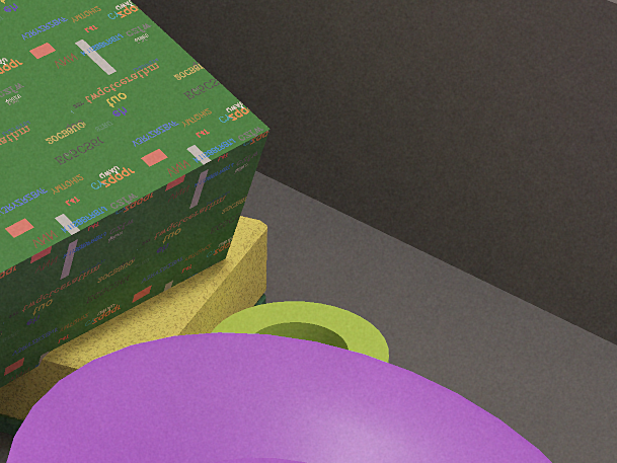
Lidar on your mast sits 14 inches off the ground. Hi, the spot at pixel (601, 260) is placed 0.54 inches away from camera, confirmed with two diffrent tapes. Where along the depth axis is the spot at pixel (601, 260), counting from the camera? Roughly 26.9 inches. The 0.54 inches figure must have the wrong number or unit.
